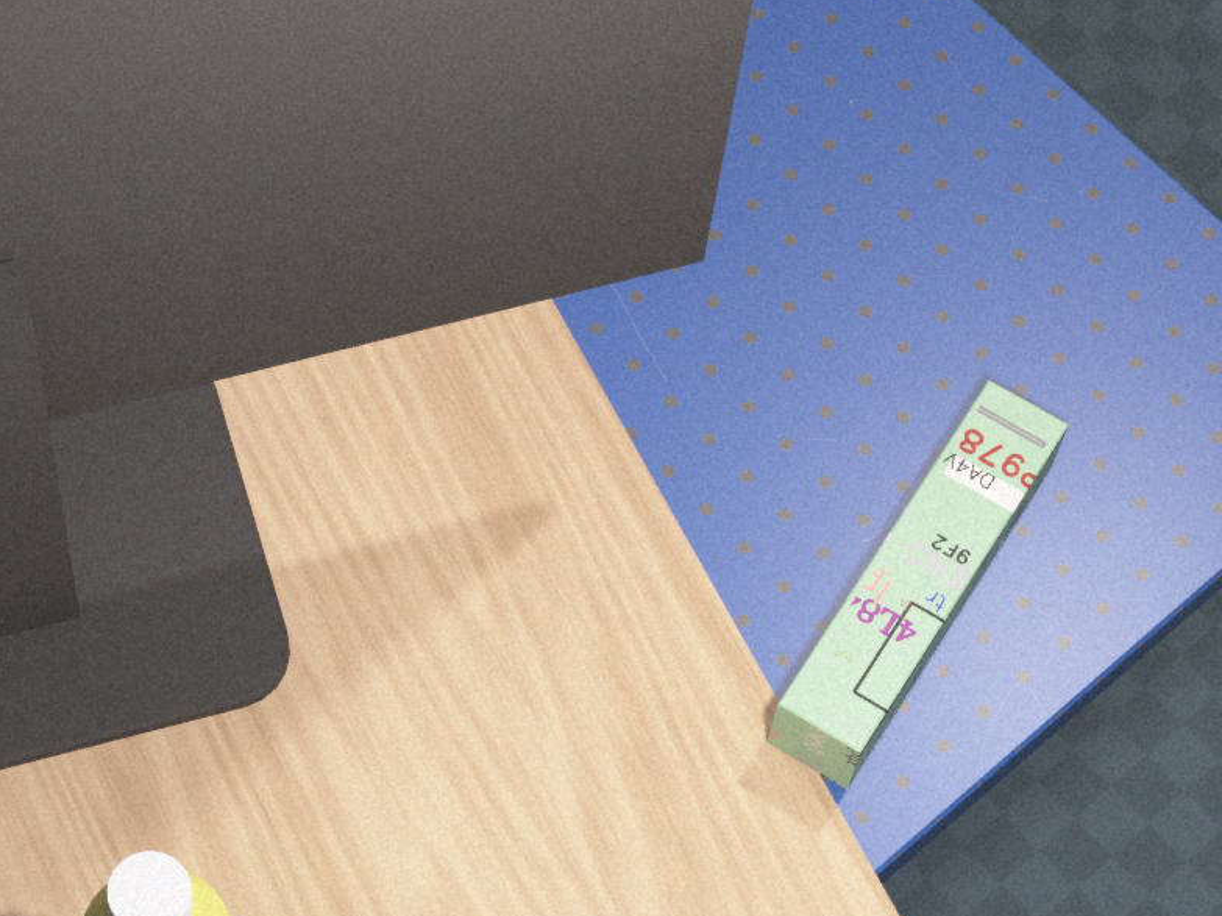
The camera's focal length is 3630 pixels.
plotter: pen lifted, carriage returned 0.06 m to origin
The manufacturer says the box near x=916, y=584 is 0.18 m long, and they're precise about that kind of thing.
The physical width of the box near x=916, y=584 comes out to 0.04 m.
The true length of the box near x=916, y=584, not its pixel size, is 0.18 m.
